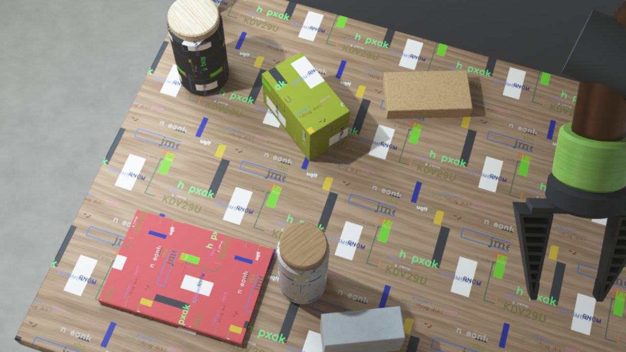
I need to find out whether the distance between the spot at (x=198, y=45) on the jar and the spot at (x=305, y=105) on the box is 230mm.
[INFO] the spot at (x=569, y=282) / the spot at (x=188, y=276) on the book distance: 522mm
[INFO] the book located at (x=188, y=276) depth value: 1095mm
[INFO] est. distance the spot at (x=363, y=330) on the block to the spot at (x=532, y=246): 303mm
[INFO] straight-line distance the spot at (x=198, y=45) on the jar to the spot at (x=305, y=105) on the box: 169mm
